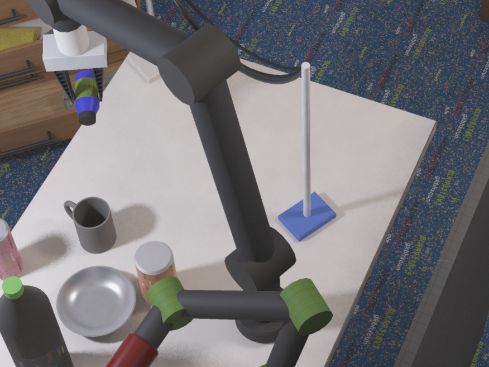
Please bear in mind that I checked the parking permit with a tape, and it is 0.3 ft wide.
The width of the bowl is 0.5 ft.
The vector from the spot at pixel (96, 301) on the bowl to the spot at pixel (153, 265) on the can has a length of 0.5 ft.
